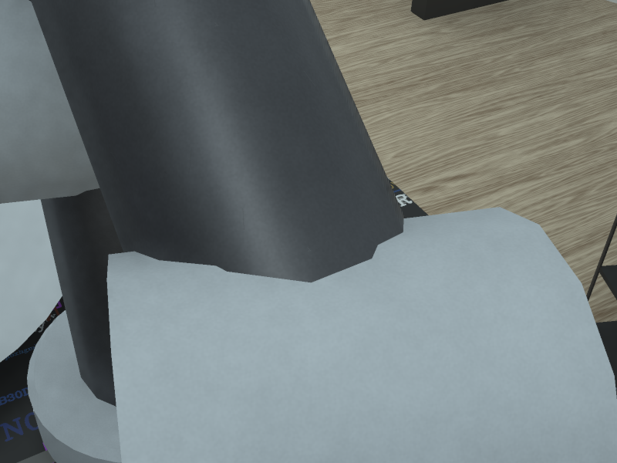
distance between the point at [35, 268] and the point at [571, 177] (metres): 1.87
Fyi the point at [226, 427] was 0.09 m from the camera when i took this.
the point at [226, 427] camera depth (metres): 0.09
